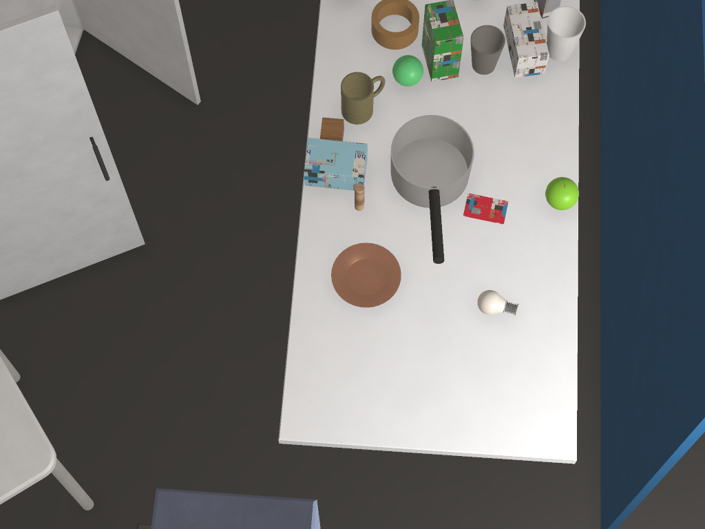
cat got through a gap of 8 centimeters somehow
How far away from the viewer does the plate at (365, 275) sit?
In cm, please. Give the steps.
Actual size ≈ 13.9 cm
Edge pixels: (342, 251), (389, 298)
Size in the image = √((389 − 342)² + (298 − 251)²) = 66 px
Focal length ≈ 1320 px
Distance = focal length × actual size ÷ size in the image = 1320 × 13.9 ÷ 66 = 278.0 cm
